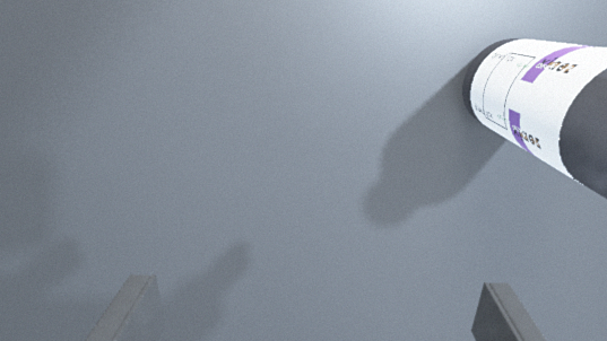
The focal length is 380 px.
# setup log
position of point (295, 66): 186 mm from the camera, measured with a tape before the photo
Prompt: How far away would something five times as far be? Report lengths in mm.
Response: 930 mm

